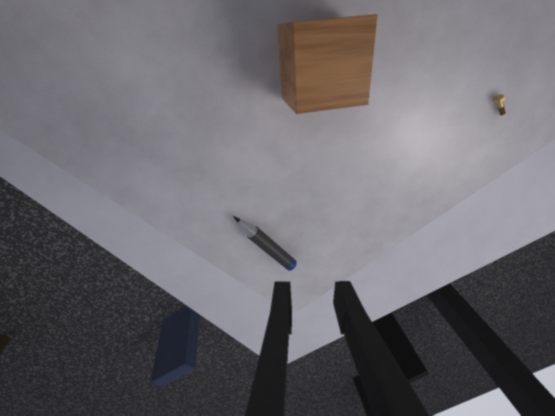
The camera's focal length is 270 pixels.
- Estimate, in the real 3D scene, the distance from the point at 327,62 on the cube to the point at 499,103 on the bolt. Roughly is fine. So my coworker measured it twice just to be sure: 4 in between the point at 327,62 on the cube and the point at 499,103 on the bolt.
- 4 in
